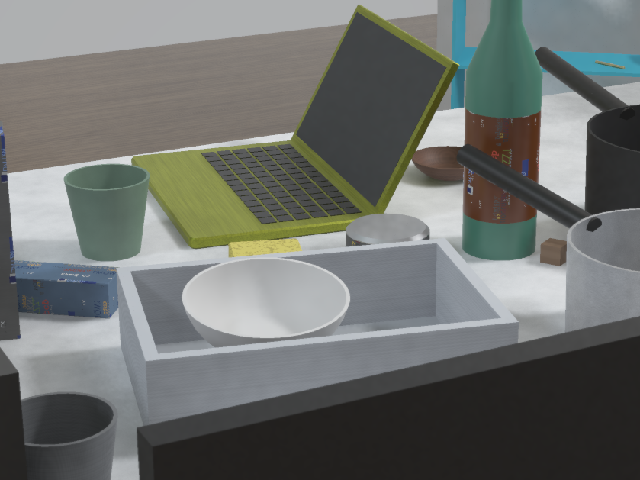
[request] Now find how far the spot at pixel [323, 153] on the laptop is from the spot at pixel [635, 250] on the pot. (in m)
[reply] about 0.5 m
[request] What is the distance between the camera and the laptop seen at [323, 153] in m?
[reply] about 1.9 m
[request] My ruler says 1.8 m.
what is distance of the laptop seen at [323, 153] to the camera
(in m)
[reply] 1.8 m
